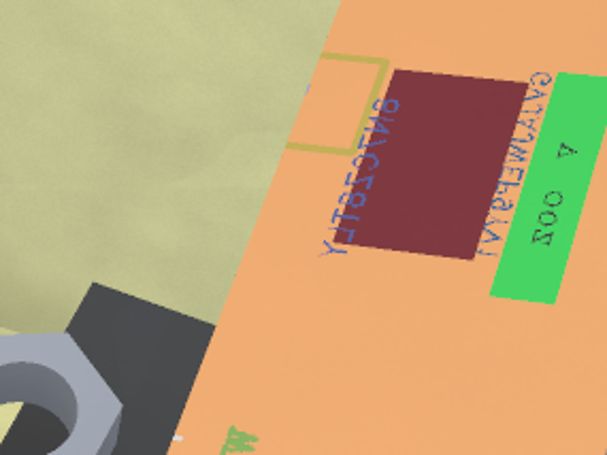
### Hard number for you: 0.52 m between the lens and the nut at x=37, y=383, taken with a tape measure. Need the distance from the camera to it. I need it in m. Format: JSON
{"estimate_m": 0.52}

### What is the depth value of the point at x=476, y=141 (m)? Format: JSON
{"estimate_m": 0.338}

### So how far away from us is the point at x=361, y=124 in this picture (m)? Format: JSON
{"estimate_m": 0.345}

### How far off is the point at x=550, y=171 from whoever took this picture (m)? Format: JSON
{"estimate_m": 0.332}

